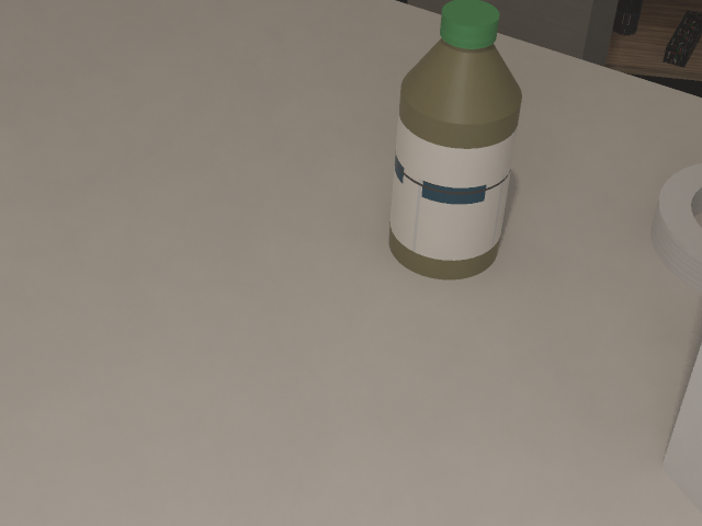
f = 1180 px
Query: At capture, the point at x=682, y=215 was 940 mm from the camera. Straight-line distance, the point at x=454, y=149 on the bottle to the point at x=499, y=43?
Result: It comes to 398 mm.
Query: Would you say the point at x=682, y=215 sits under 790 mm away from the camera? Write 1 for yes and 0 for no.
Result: 0
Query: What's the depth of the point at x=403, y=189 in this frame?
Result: That's 887 mm.
